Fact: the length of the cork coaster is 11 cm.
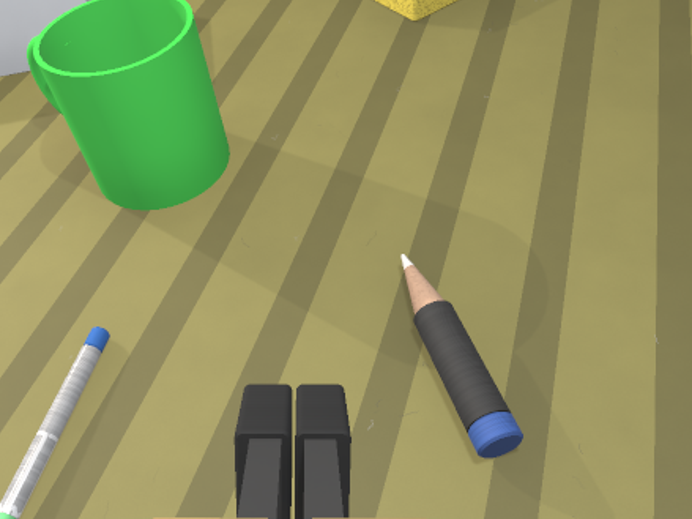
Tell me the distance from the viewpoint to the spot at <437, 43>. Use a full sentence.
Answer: The depth of the spot at <437, 43> is 45 cm.
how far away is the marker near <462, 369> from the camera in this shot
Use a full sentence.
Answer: The distance between the lens and the marker near <462, 369> is 25.4 cm.
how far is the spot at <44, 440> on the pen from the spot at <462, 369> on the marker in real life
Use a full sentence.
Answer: In the real scene, the spot at <462, 369> on the marker and the spot at <44, 440> on the pen are separated by 17.7 cm, point to point.
